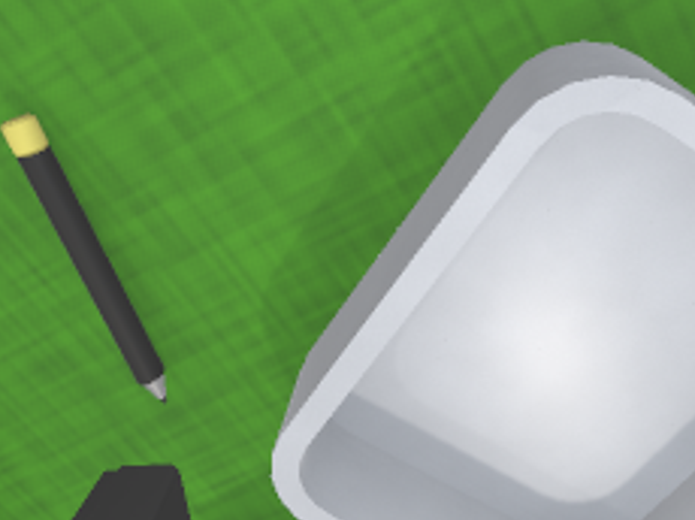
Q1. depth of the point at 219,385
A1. Approx. 24.4 centimetres.

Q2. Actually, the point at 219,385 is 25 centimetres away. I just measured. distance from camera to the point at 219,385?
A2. 25 centimetres.

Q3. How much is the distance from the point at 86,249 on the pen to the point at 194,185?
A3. Approx. 3.8 centimetres.

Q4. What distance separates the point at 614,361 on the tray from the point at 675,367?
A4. Approx. 2 centimetres.

